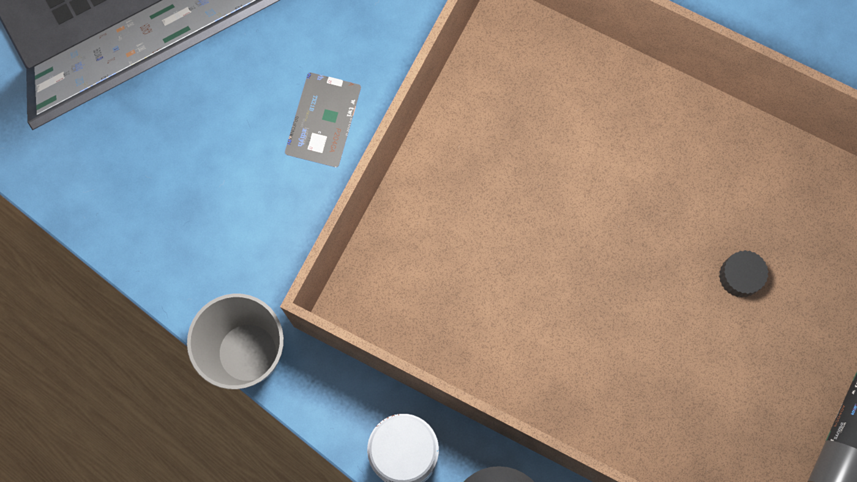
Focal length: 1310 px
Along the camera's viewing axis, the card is 126.1 centimetres out.
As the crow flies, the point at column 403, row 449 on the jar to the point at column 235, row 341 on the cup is 22 centimetres.
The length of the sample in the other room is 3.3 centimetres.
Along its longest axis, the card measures 8.6 centimetres.
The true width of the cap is 4.4 centimetres.
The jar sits 108.1 centimetres from the camera.
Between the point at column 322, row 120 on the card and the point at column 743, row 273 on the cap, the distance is 42.2 centimetres.
